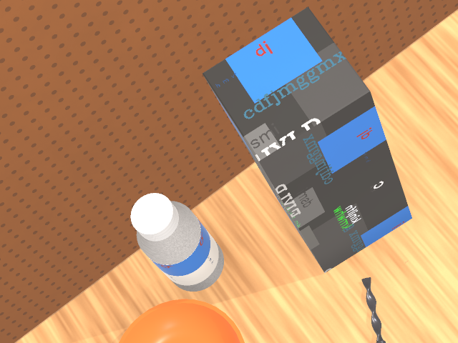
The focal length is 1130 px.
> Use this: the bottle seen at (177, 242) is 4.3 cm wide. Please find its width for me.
4.3 cm
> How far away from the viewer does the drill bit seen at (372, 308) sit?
80.2 cm
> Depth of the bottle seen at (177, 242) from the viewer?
77.8 cm
